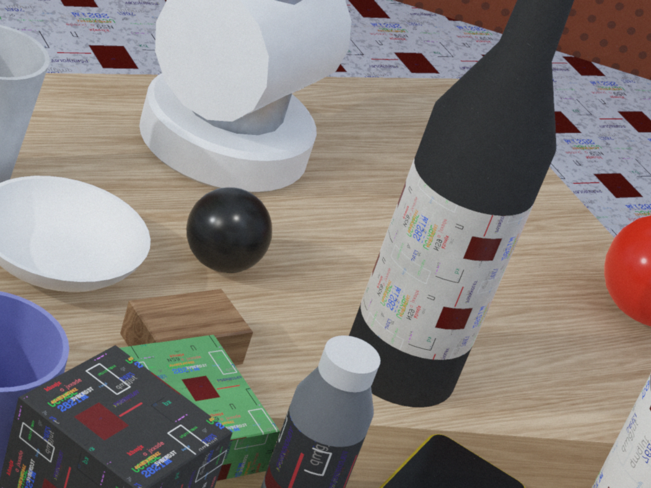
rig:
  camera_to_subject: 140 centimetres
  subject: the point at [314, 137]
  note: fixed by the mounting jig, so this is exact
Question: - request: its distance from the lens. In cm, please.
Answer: 140 centimetres

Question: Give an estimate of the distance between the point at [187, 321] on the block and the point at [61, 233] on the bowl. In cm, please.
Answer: 16 centimetres

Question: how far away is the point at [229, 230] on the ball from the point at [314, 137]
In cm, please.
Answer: 21.8 centimetres

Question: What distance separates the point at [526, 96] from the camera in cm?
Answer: 105 centimetres

